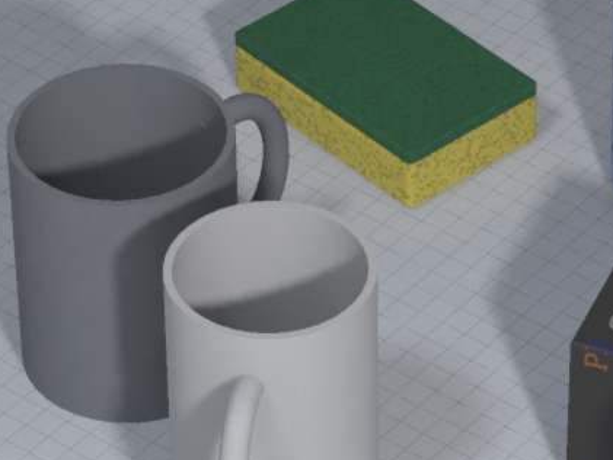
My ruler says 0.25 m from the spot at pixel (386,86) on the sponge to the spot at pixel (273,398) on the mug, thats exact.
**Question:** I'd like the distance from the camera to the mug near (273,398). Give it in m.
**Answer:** 1.47 m.

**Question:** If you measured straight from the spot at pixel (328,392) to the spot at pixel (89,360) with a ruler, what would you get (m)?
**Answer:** 0.13 m.

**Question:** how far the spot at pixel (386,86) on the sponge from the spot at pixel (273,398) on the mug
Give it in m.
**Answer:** 0.25 m.

